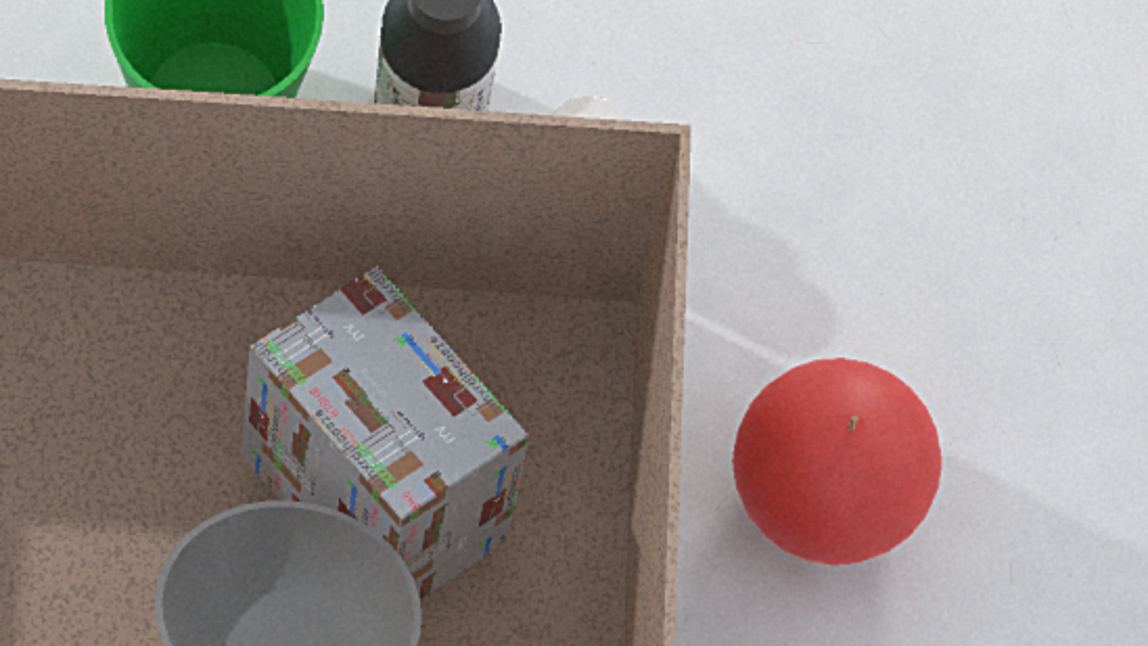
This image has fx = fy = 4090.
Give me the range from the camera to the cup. 1.75m.
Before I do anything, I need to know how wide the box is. 0.08m.
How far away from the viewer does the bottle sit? 1.66m.
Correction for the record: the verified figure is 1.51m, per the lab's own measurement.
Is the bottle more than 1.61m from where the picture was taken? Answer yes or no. No.
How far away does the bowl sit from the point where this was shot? 1.47m.
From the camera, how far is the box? 1.45m.
